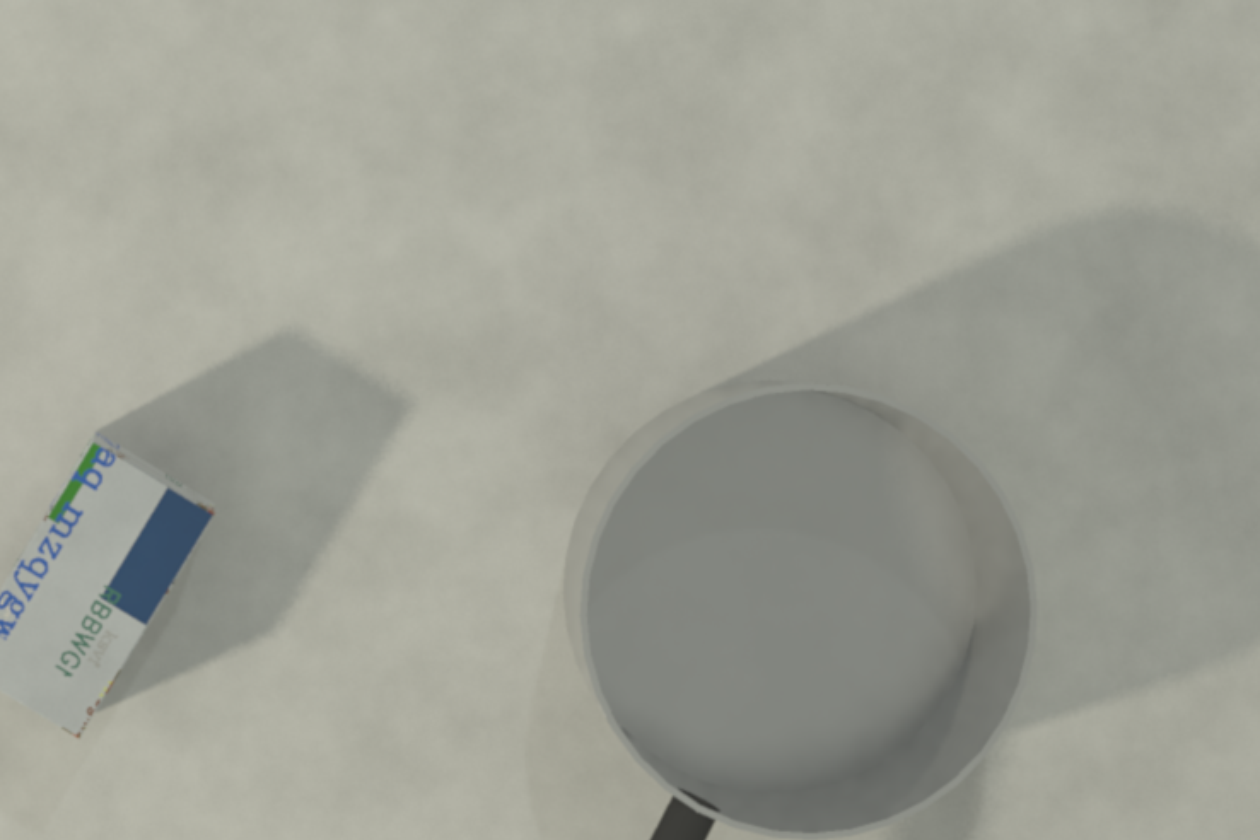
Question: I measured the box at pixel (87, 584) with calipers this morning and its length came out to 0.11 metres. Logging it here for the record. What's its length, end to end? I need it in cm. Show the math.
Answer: Real span ≈ 11.0 cm (as stated)
So the length is 11.0 cm.
